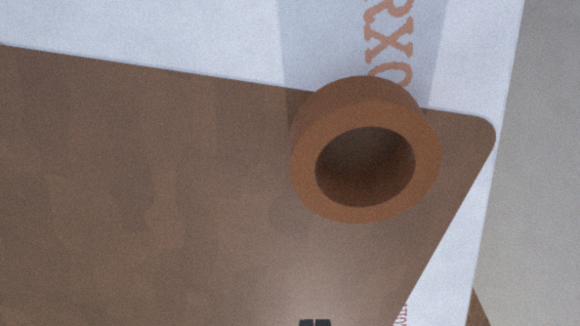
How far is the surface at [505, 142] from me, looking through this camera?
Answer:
28.6 inches
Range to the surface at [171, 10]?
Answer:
4.3 inches
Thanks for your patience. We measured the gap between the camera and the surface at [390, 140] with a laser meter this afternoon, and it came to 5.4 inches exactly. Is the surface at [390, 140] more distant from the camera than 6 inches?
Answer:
No
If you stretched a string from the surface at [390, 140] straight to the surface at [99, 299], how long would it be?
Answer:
6.4 inches
